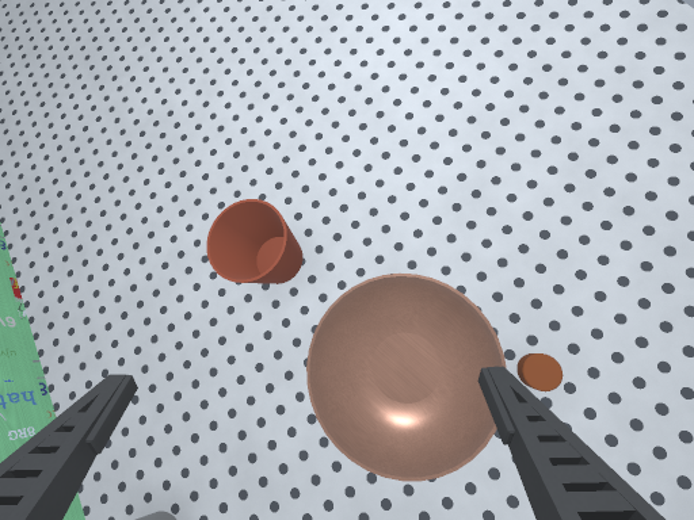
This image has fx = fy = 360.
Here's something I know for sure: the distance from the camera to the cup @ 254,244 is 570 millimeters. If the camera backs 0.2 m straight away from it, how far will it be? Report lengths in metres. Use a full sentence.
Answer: That comes to 0.77 m.
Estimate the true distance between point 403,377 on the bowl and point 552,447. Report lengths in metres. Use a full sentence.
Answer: The segment joining point 403,377 on the bowl and point 552,447 has a length of 0.412 m.
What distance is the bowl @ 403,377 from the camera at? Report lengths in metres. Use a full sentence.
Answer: The distance from the camera to the bowl @ 403,377 is 0.492 m.
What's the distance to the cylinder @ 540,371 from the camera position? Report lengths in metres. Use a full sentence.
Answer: The range from the camera to the cylinder @ 540,371 is 0.432 m.
